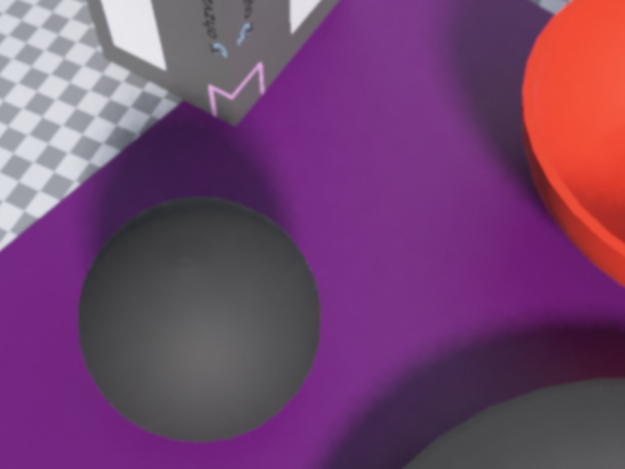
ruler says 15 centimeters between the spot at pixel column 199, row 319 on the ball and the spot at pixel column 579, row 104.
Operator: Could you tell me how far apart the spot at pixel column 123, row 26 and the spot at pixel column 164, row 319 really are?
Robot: Taking depth into account, the spot at pixel column 123, row 26 and the spot at pixel column 164, row 319 are 12.7 centimeters apart.
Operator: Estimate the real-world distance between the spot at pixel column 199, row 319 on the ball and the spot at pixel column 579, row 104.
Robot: Measured point to point, the spot at pixel column 199, row 319 on the ball and the spot at pixel column 579, row 104 are 15 centimeters apart.
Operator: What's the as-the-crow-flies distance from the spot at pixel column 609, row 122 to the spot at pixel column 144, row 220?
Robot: The Euclidean distance from the spot at pixel column 609, row 122 to the spot at pixel column 144, row 220 measures 15.8 centimeters.
